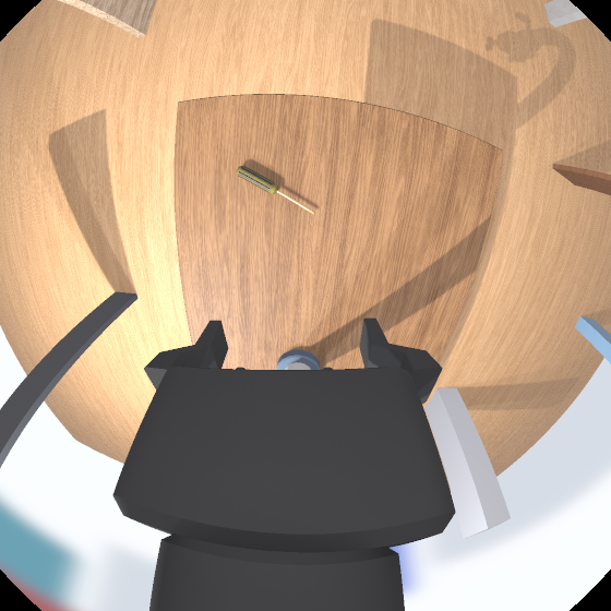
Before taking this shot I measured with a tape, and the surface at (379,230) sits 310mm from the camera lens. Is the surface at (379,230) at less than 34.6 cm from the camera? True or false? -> True.
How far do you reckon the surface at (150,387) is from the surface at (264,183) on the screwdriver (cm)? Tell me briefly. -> It comes to 182.6 cm.
